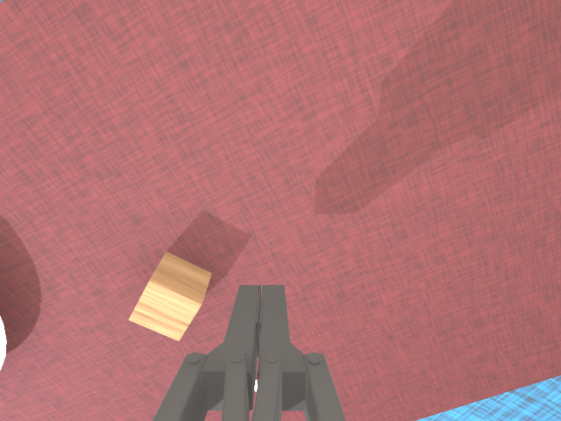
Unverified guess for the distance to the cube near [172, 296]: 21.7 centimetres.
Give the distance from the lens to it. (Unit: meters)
0.183 m.

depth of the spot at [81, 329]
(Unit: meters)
0.23 m.

